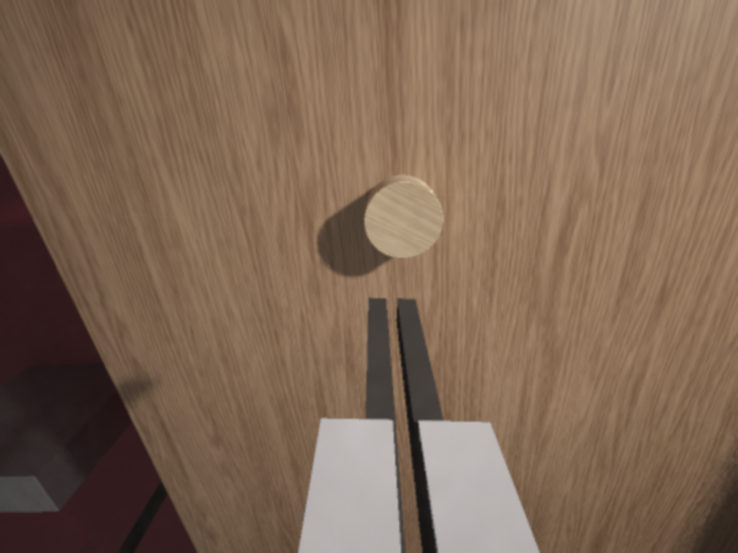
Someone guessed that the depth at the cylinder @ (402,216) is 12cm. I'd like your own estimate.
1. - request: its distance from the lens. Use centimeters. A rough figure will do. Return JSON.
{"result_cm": 26}
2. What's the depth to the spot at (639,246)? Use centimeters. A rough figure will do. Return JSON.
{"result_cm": 30}
